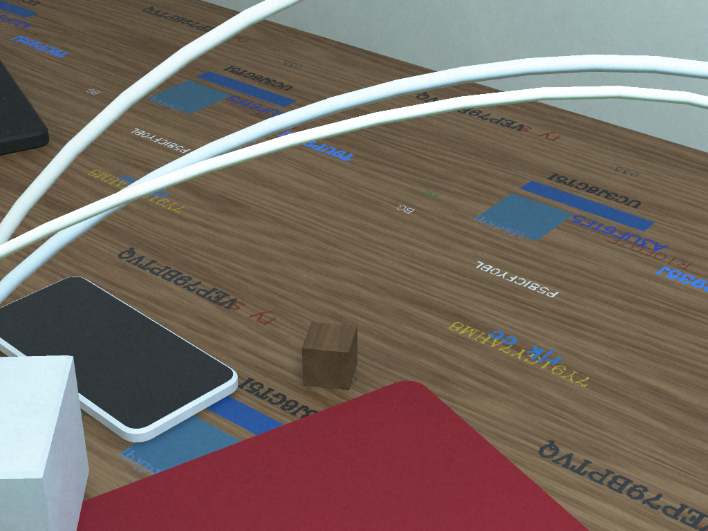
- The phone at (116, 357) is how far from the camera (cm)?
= 67.6
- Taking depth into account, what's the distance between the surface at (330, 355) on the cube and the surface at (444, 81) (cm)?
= 20.1
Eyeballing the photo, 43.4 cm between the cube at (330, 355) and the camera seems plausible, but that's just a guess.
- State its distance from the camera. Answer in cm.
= 65.6
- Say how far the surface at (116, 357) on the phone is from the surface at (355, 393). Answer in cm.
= 12.2
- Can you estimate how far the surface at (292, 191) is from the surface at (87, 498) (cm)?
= 30.3
